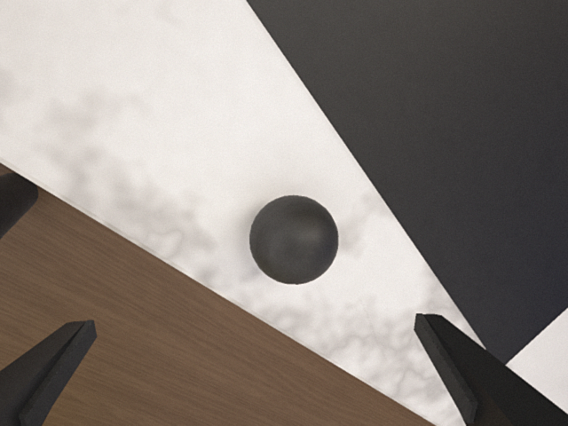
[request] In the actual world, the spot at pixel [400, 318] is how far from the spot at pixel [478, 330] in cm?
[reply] ~4.3cm
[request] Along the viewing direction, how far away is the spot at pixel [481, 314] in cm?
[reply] ~16.8cm
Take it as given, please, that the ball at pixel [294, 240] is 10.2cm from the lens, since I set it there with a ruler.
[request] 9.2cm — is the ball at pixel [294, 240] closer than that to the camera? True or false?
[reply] false
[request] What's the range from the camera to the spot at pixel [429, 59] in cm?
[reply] ~12.4cm
